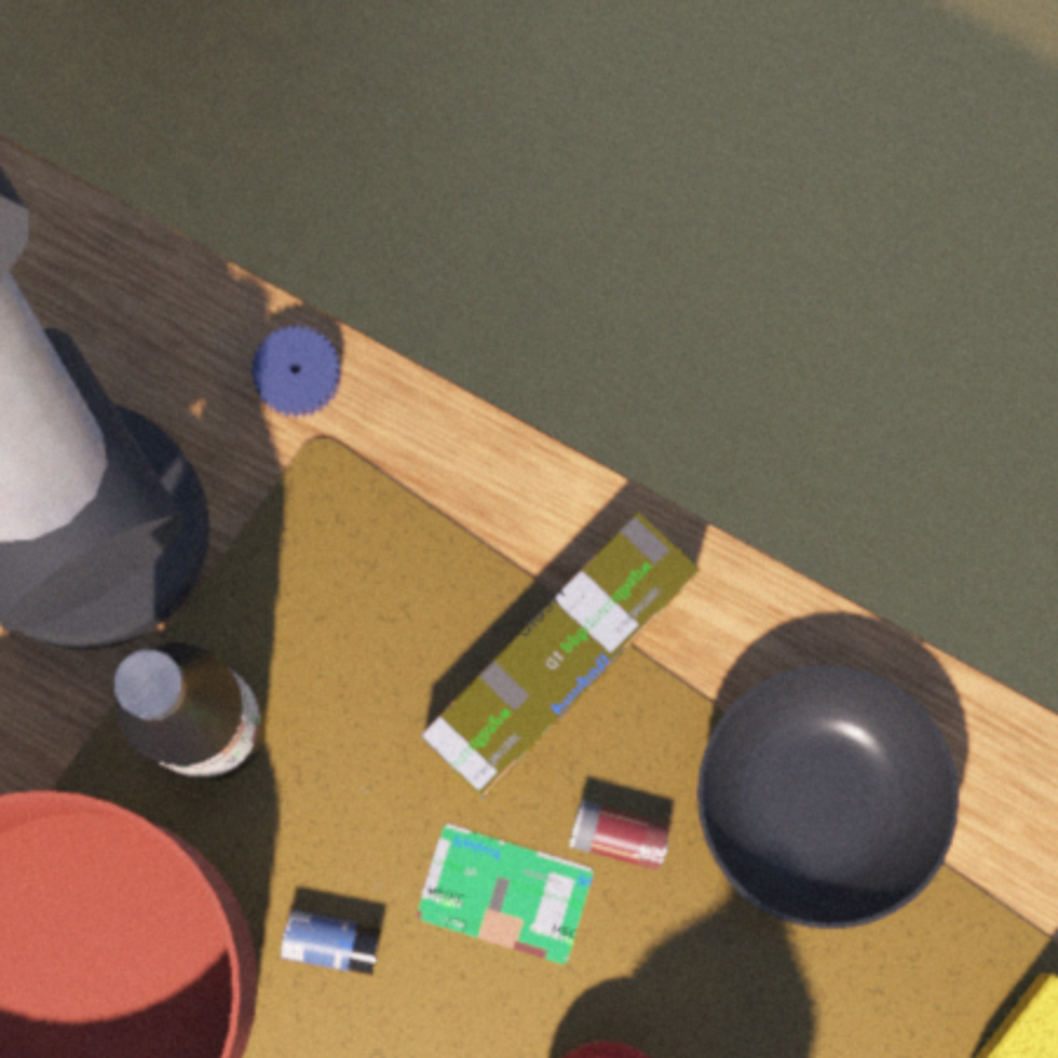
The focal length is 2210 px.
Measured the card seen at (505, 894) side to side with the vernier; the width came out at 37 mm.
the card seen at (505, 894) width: 37 mm
